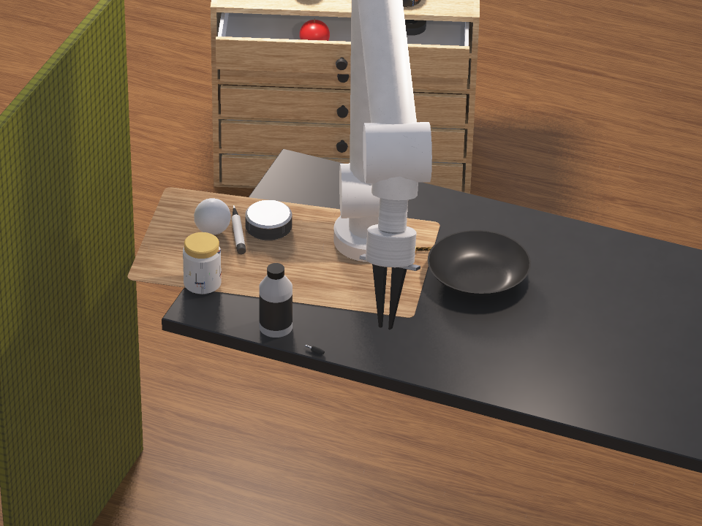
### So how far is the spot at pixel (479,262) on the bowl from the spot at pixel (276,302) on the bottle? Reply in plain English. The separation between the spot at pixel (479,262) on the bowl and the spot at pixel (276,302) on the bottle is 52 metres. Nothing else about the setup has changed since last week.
It looks closer to 0.42 metres, so I'd double-check that 52 metres.

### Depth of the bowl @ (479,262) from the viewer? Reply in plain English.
Roughly 4.88 metres from the viewpoint.

